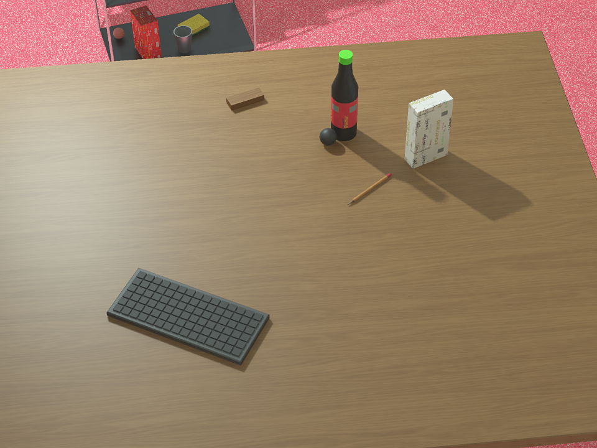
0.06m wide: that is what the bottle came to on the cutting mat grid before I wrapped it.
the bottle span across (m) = 0.06
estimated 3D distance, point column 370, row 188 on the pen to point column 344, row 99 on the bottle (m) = 0.21
